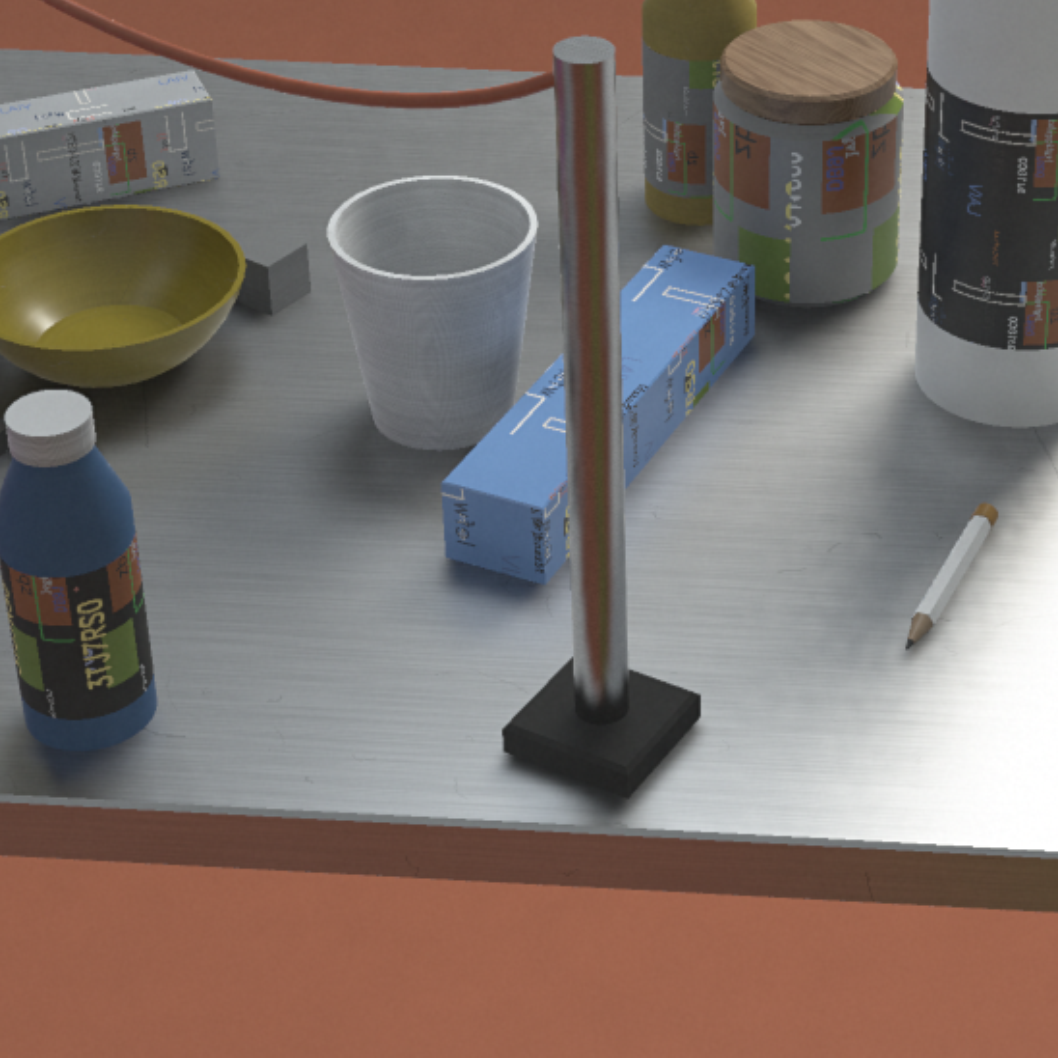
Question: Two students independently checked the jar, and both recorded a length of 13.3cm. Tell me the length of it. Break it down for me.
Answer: Actual size ~ 13.3 cm, as given
No estimate is needed, so the answer is 13.3 cm.
